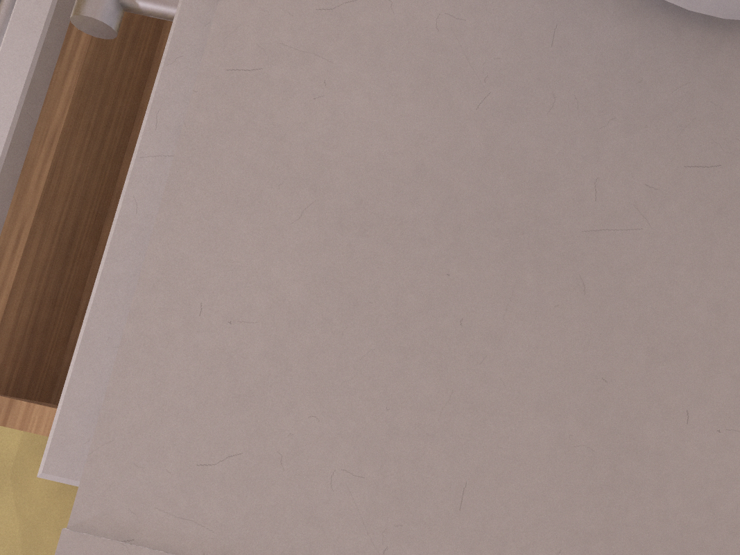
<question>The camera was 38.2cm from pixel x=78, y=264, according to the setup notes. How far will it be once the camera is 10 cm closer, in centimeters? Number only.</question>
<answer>28.2</answer>
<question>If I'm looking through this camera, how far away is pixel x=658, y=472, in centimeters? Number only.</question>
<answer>17.6</answer>
